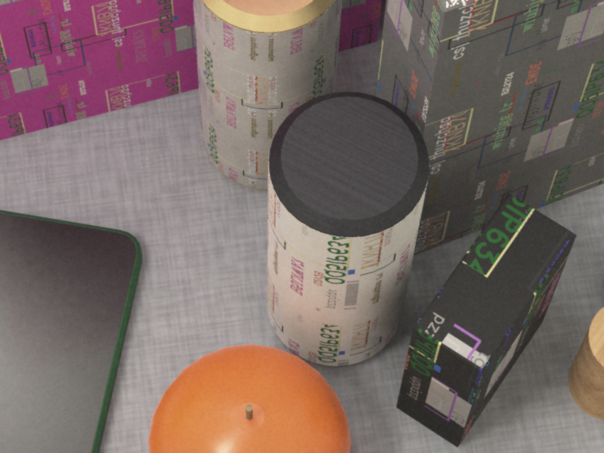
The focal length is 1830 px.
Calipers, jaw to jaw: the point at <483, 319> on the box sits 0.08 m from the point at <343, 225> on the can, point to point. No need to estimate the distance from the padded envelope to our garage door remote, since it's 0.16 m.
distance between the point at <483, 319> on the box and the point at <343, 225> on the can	0.08 m.
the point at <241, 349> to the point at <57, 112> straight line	0.17 m.
